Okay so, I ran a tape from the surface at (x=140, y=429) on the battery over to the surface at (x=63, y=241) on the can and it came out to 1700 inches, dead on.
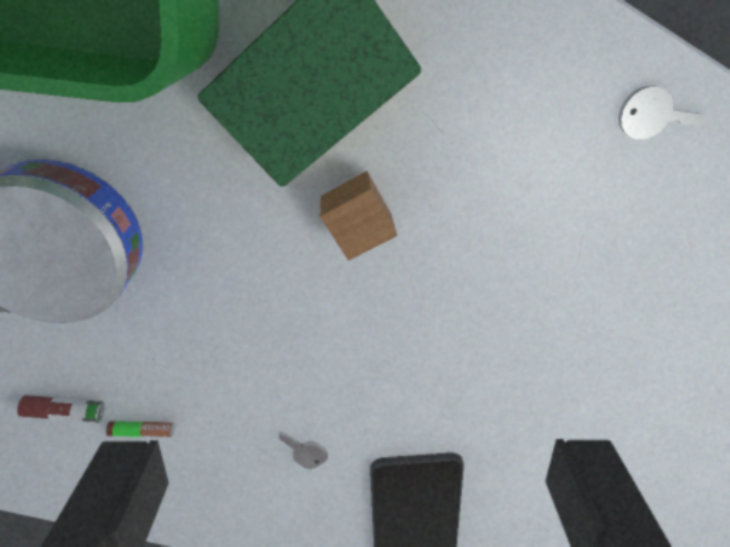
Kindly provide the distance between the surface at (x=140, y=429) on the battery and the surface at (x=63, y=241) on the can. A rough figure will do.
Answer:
It looks closer to 6 inches, so I'd double-check that 1700 inches.
